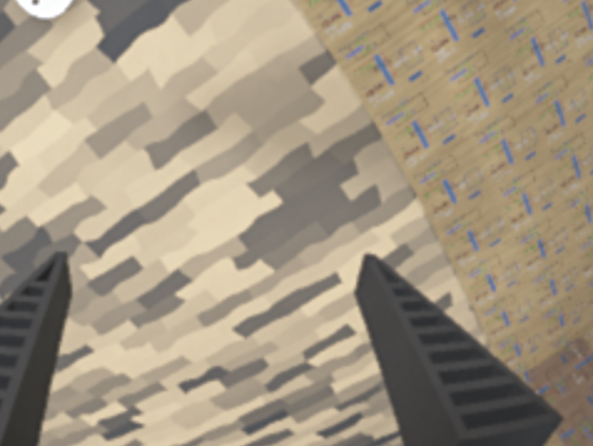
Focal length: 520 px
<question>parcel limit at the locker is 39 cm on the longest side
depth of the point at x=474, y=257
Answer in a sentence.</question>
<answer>The point at x=474, y=257 sits about 137.8 cm away.</answer>
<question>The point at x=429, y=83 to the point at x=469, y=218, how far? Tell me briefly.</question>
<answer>Estimated: 38.4 cm.</answer>
